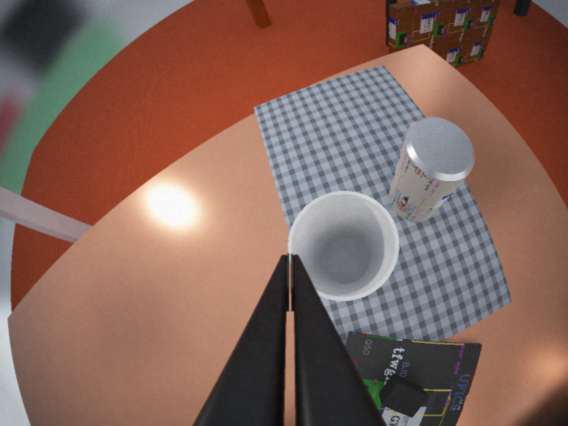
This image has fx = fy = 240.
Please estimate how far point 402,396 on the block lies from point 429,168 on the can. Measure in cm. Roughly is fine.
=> ~22 centimeters
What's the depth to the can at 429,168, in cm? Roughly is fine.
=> Roughly 16 centimeters from the viewpoint.
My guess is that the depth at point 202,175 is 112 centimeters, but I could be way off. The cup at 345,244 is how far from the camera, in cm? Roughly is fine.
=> Roughly 28 centimeters from the viewpoint.
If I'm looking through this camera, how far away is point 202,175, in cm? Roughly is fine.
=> The depth is 38 centimeters.
